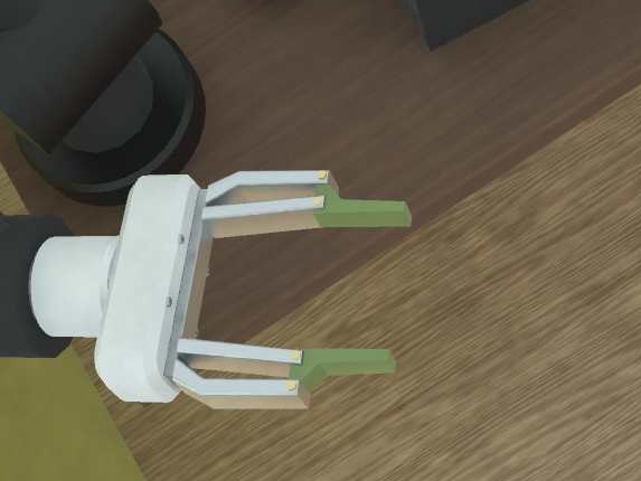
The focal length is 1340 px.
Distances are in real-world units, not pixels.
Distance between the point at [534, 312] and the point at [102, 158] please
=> 77.8cm.
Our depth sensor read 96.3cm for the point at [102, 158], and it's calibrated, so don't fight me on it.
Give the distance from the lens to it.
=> 96.3cm.
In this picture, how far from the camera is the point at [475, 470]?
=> 164.2cm.
